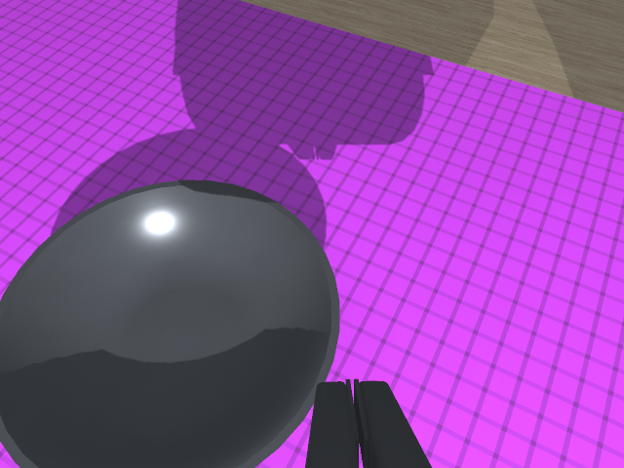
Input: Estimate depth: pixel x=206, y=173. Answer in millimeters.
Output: The depth of pixel x=206, y=173 is 261 millimetres.
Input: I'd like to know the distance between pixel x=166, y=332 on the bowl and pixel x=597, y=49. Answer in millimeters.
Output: The distance from pixel x=166, y=332 on the bowl to pixel x=597, y=49 is 1736 millimetres.
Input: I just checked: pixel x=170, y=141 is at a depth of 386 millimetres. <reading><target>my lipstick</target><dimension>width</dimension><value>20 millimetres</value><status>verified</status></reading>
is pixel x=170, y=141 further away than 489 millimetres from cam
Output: No.
